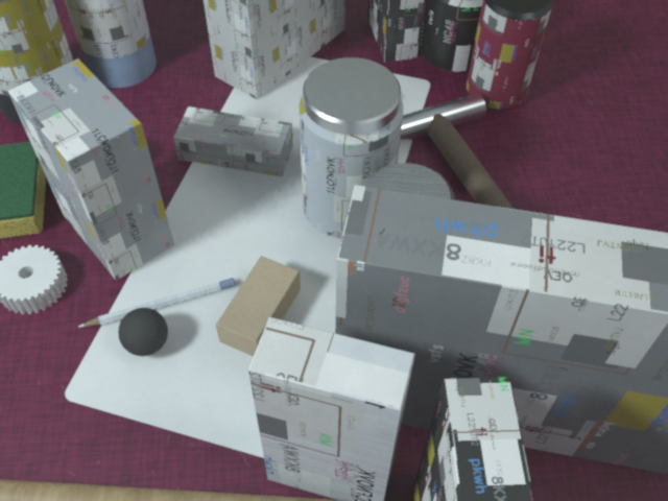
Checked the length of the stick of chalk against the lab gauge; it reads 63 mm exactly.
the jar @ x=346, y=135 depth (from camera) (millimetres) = 585
